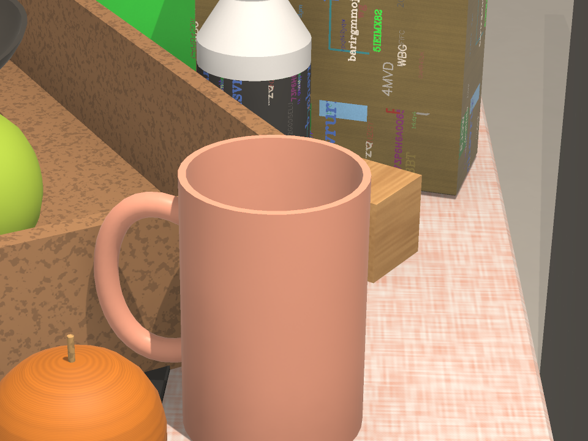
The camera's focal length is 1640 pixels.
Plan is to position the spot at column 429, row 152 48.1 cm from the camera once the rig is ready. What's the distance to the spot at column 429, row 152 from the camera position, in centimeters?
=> 84.2 cm
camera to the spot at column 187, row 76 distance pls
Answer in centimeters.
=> 79.7 cm
